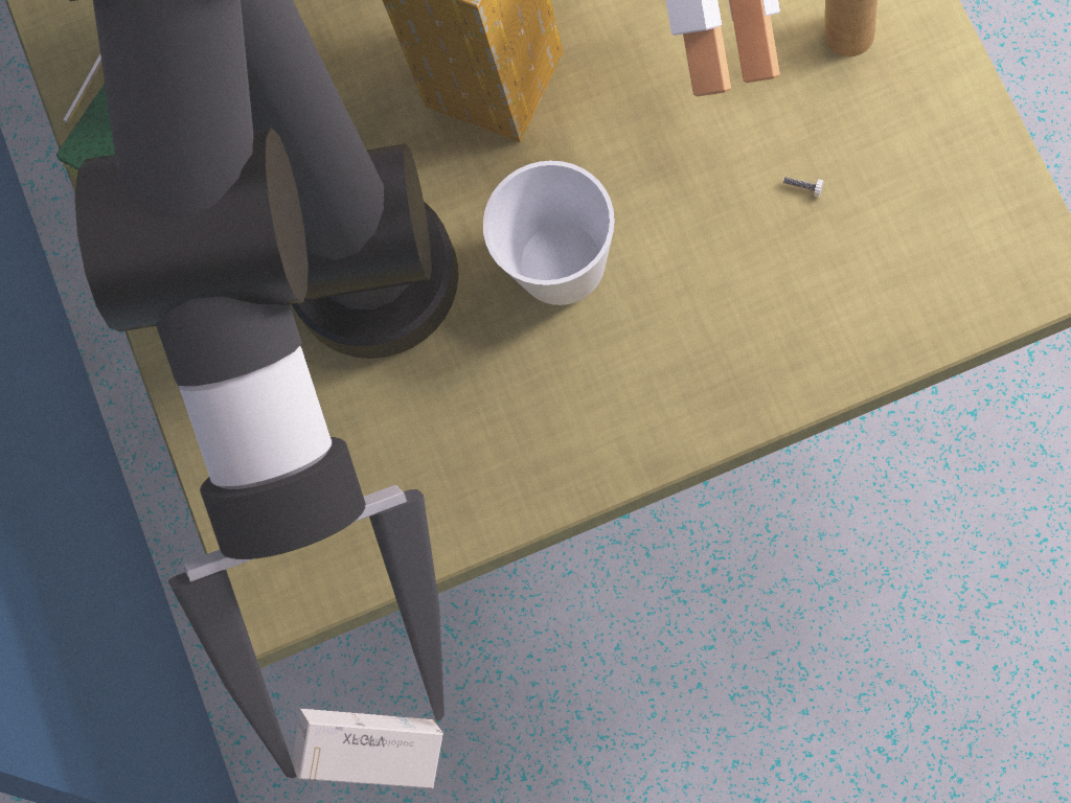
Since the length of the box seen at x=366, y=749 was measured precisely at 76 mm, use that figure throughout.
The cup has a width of 88 mm.
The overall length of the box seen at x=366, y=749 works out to 76 mm.
